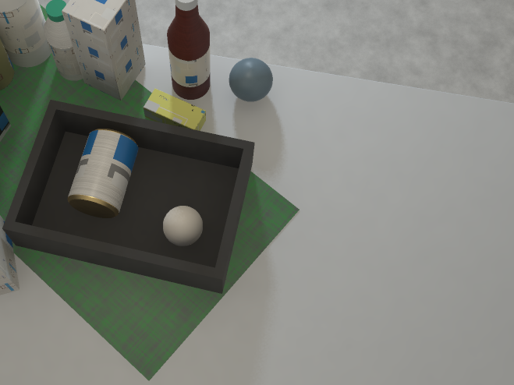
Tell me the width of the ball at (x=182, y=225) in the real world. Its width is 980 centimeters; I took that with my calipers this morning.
That 980 centimeters doesn't fit this picture. I'd estimate 5.3 centimeters.
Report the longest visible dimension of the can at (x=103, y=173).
Approx. 12.3 centimeters
